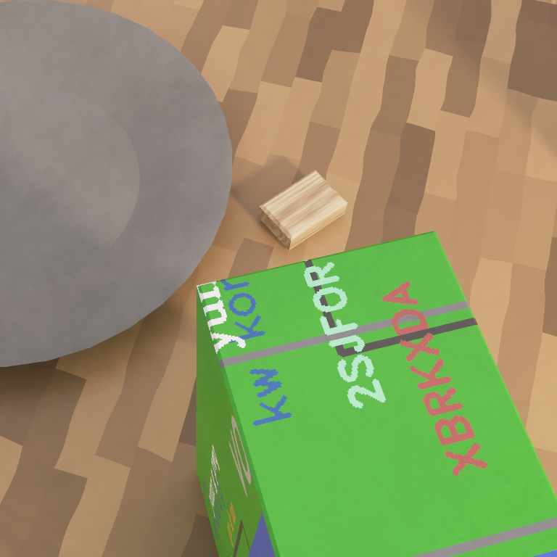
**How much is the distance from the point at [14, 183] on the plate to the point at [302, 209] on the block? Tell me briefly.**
Just about 14 cm.

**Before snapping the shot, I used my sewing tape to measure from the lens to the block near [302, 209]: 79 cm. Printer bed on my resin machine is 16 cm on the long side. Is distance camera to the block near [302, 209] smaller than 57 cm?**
no

